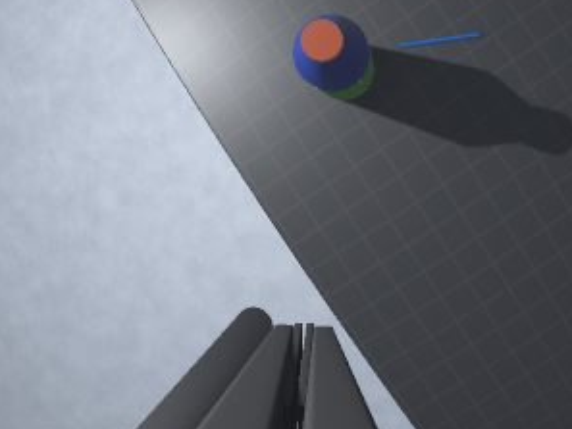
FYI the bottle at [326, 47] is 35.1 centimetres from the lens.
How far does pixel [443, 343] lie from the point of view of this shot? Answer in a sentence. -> That's 53.6 centimetres.
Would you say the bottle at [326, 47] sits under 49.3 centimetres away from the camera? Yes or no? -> Yes
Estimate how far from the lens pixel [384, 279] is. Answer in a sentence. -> The depth is 53.8 centimetres.
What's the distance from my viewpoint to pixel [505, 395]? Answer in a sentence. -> That's 53.1 centimetres.
